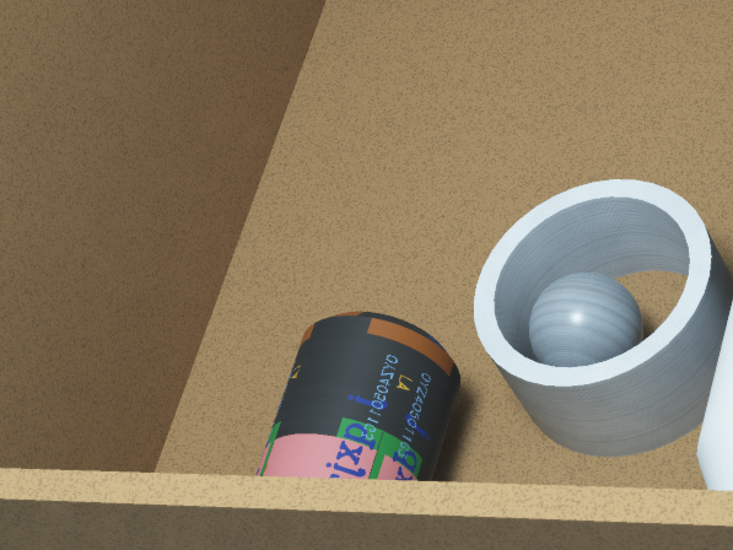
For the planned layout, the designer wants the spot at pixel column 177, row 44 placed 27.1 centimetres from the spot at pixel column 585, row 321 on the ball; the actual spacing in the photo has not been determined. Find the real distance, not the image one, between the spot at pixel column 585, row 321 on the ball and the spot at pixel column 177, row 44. 22.3 centimetres or so.
